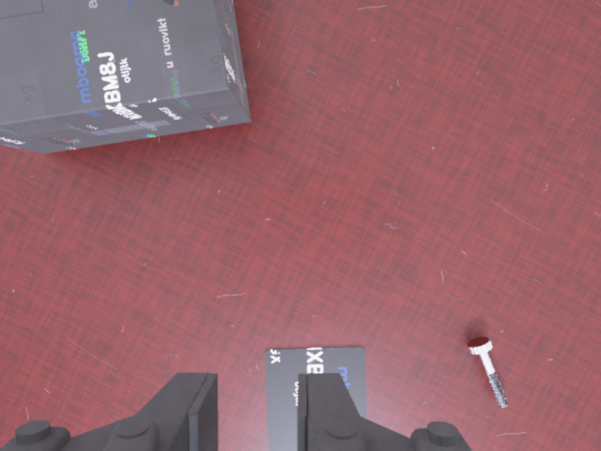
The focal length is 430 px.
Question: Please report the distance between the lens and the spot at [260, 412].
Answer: 23.3 cm

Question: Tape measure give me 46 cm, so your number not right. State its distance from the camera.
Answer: 46 cm

